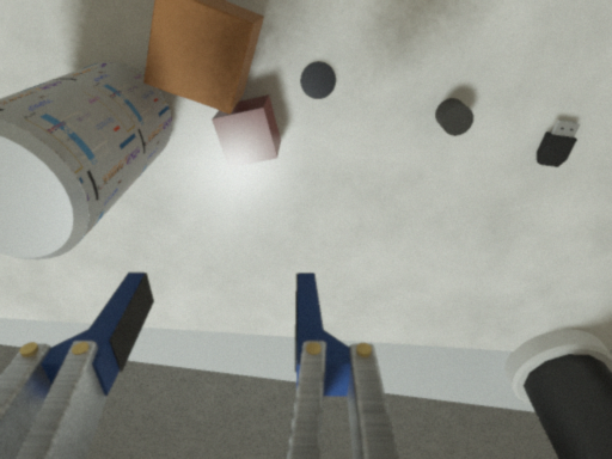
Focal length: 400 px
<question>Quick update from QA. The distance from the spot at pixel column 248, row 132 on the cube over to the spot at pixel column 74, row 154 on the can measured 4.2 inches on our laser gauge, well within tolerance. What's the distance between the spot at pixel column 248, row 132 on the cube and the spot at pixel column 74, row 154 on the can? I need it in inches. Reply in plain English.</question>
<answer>It comes to 4.2 inches.</answer>
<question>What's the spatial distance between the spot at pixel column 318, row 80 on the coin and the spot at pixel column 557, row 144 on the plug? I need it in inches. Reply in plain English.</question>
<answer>It comes to 6.8 inches.</answer>
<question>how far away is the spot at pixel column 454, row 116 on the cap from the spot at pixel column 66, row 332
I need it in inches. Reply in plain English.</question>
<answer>I get 16.4 inches.</answer>
